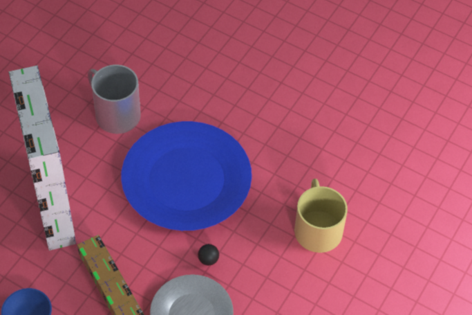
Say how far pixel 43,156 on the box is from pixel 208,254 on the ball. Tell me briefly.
0.38 m
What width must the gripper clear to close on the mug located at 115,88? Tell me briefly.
Maybe 0.09 m.
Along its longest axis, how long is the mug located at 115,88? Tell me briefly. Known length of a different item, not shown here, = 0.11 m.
0.14 m end to end.
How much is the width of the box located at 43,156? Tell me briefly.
roughly 0.05 m
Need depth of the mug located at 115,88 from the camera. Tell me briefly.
Estimated at 2.24 m.
